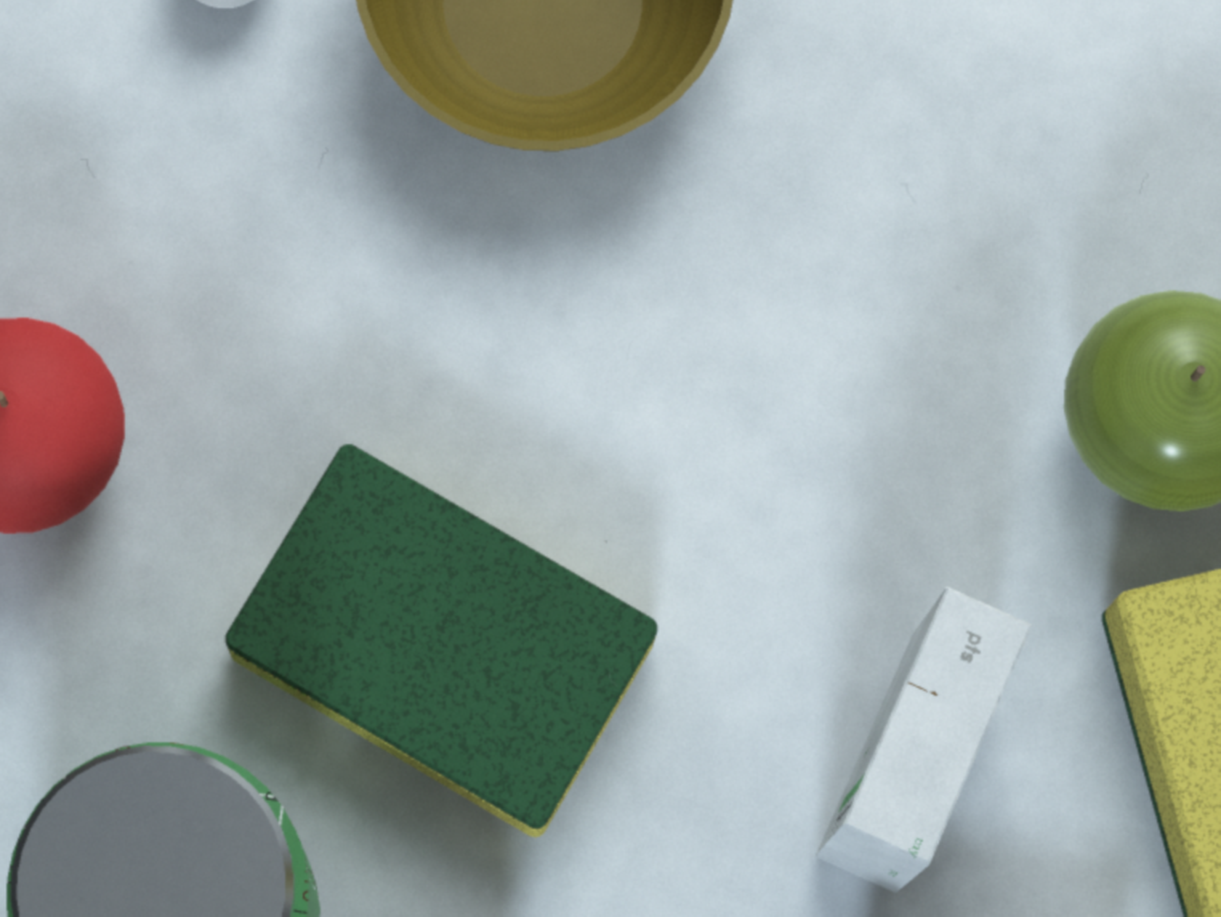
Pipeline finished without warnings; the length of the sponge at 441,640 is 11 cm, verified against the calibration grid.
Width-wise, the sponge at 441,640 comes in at 7.3 cm.
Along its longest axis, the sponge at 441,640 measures 11 cm.
